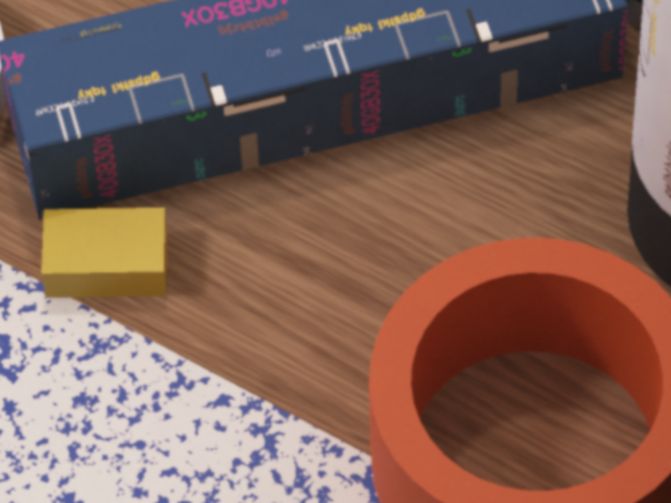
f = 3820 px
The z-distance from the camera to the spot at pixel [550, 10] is 122.7 centimetres.
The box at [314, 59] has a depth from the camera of 121.9 centimetres.
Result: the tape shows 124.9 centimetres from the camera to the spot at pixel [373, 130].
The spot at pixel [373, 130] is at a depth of 124.9 centimetres.
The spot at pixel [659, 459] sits 113.4 centimetres from the camera.
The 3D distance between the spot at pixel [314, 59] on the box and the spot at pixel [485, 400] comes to 12.2 centimetres.
